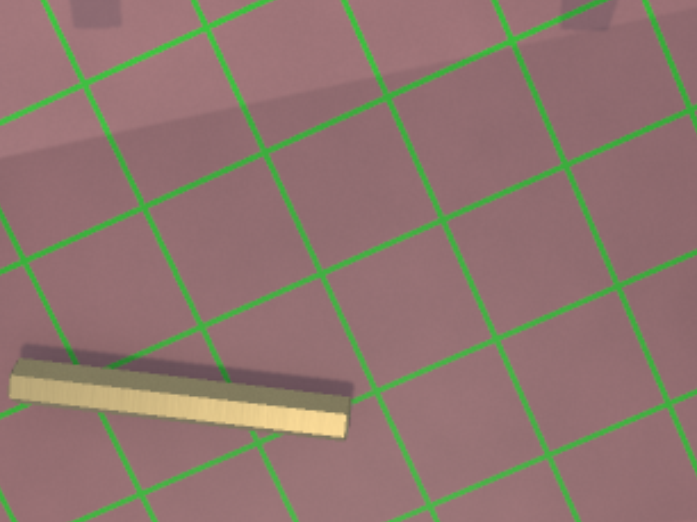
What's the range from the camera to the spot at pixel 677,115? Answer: 20.6 cm
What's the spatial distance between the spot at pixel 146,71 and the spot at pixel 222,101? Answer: 1.7 cm
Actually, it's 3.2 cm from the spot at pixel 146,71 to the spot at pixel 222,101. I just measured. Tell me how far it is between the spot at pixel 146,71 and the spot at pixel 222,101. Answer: 3.2 cm
